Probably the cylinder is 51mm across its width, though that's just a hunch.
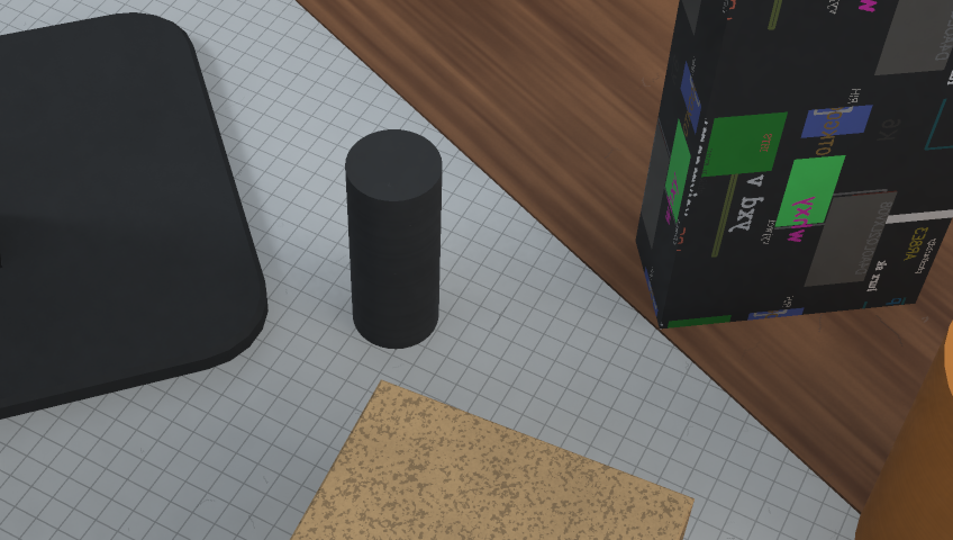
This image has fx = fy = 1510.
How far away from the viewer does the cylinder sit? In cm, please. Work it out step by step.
Physical size ≈ 2.8 cm
Opposite edges: (348, 239), (439, 239)
Size in the image = 439 - 348 = 91 px
Distance = focal length × physical size / size in the image = 1510 × 2.8 / 91 = 46.5 cm
